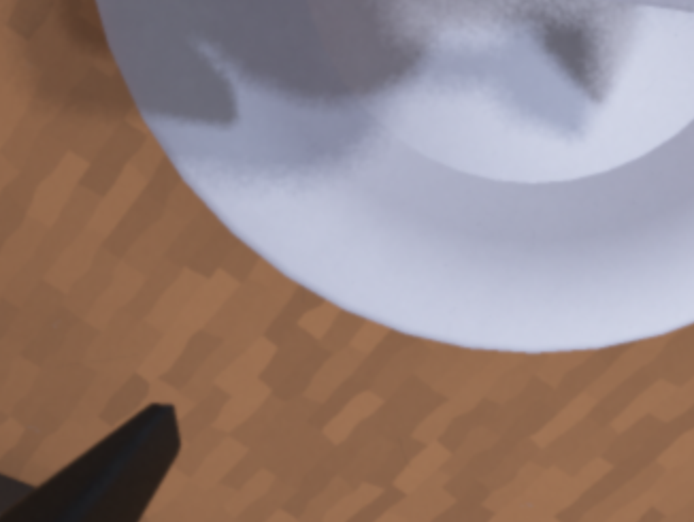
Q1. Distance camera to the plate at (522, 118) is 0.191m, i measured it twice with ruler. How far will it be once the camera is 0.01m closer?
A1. 0.181m.

